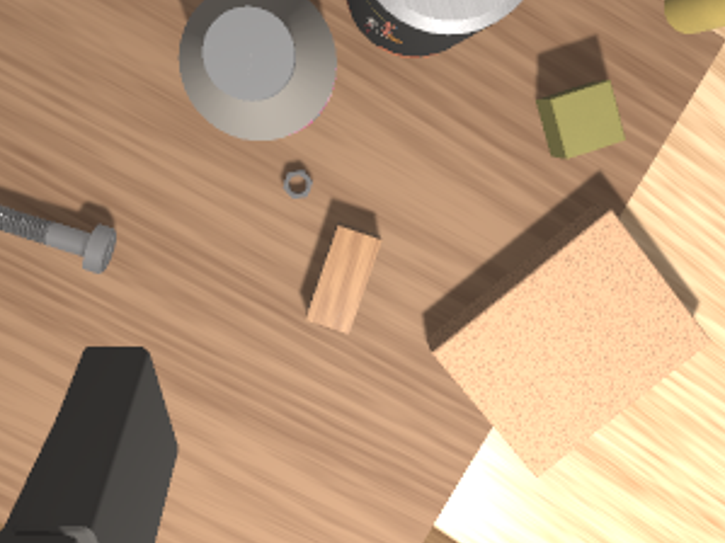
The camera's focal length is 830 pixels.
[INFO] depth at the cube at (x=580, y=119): 14.9 inches
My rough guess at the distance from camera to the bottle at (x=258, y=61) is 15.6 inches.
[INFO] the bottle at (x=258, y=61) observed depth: 10.7 inches
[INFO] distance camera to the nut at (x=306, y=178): 15.7 inches
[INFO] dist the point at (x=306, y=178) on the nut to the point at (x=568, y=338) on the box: 5.8 inches
